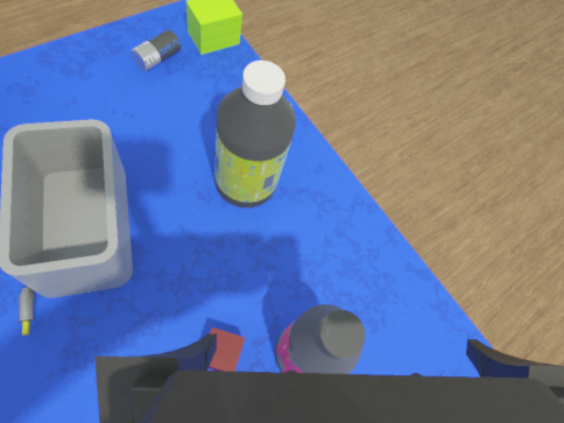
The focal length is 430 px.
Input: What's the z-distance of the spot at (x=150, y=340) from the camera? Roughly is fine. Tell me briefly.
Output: About 37 cm from the camera.
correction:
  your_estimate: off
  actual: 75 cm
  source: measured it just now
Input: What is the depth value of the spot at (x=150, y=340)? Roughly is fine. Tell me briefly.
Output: 75 cm from the camera.
